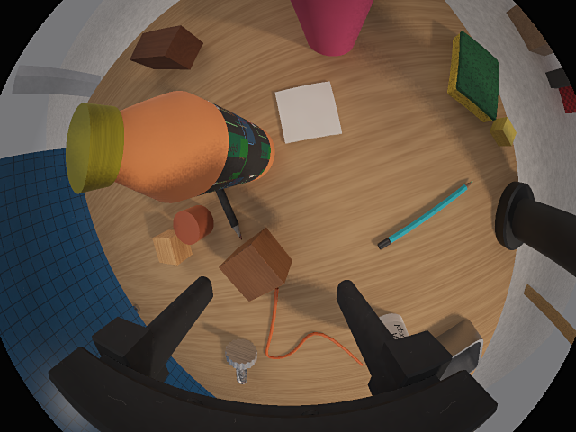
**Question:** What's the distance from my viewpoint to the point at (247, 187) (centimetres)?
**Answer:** About 19 cm

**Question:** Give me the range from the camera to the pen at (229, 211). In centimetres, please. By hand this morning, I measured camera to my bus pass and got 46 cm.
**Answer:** About 19.1 cm

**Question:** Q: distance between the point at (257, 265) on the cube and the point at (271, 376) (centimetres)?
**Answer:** About 28.6 cm

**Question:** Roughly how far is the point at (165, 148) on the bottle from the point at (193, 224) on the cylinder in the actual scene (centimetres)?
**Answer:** About 13.7 cm

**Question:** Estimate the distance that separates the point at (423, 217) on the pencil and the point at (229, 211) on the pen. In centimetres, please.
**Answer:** About 19.6 cm

